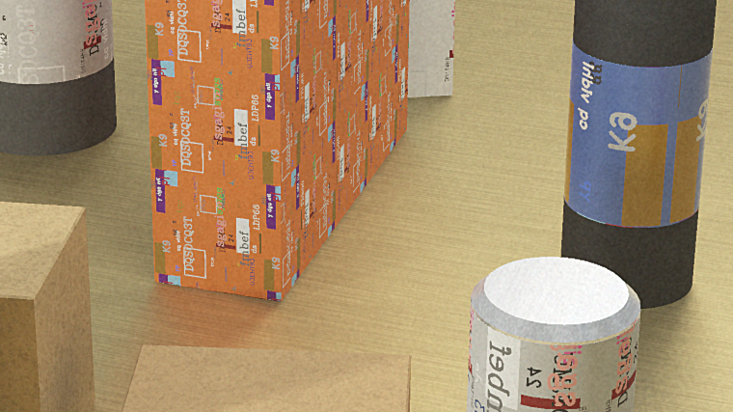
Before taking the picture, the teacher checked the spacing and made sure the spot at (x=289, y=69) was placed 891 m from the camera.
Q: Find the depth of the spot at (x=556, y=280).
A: 660 millimeters.
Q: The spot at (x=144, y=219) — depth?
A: 1001 millimeters.
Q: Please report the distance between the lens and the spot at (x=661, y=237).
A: 912 millimeters.
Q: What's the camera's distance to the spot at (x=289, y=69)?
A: That 891 m doesn't fit this picture. I'd estimate 891 millimeters.
